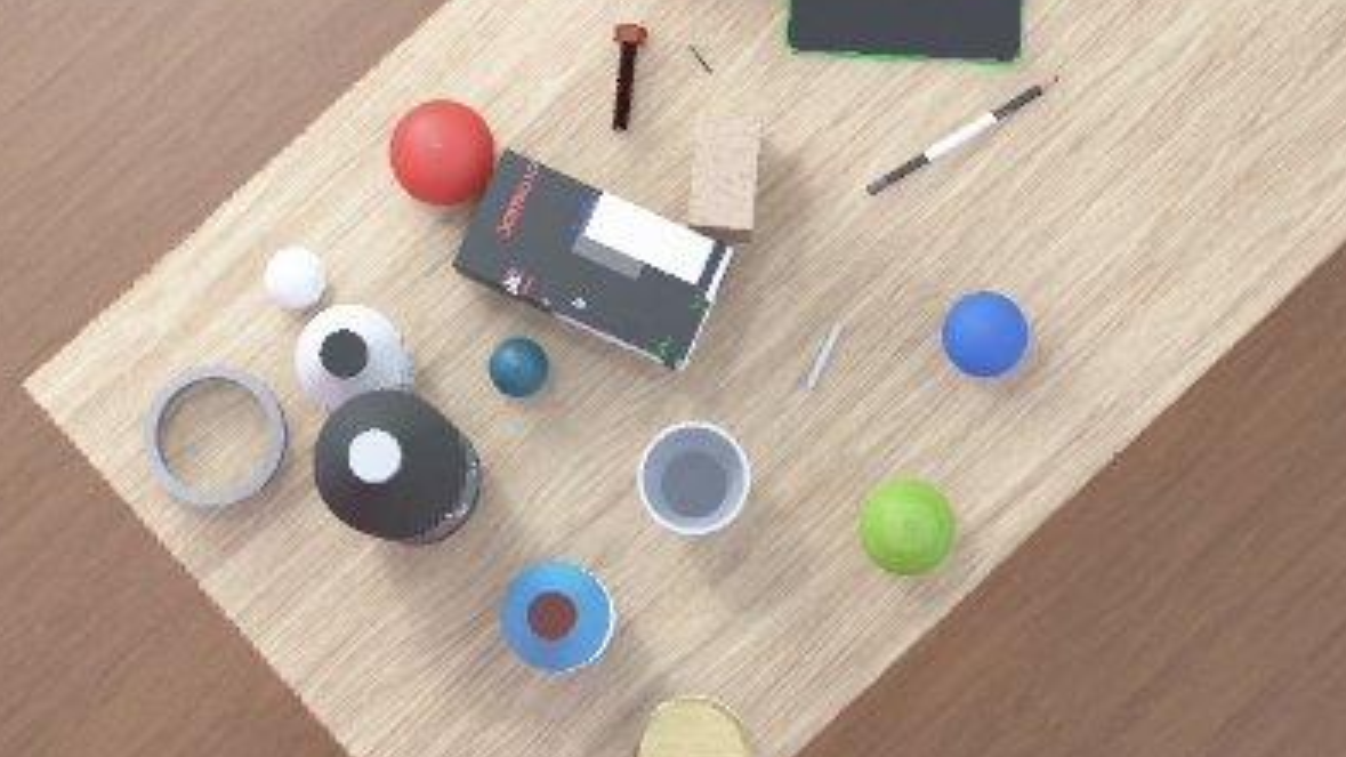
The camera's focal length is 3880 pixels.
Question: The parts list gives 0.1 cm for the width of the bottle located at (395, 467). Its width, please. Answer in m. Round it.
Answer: Roughly 0.1m. The 0.1 cm figure must have the wrong number or unit.

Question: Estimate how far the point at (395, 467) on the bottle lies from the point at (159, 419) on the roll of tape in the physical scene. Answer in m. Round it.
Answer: Roughly 0.3m

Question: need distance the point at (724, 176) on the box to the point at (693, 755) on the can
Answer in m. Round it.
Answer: Roughly 0.4m

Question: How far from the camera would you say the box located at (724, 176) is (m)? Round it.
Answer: Roughly 2.5m

